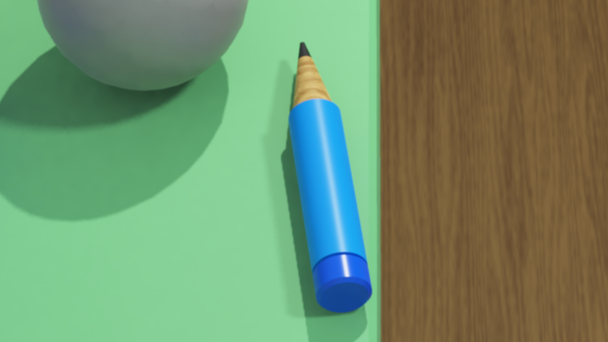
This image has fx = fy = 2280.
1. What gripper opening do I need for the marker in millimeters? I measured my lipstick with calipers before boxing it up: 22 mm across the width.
Around 14 mm
